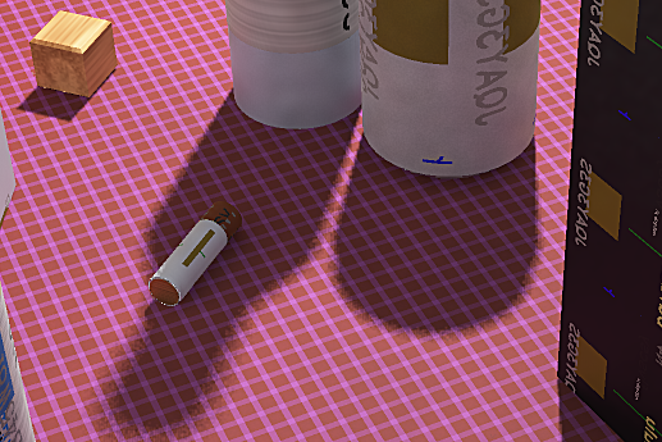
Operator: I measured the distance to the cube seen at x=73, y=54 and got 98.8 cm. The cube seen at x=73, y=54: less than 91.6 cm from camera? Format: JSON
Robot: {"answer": false}
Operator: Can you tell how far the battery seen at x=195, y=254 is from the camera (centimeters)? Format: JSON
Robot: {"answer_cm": 87.2}
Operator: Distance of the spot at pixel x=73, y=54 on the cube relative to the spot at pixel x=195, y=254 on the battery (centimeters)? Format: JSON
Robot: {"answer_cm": 17.9}
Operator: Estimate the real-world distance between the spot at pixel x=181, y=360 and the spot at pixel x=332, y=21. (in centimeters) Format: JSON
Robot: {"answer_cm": 21.5}
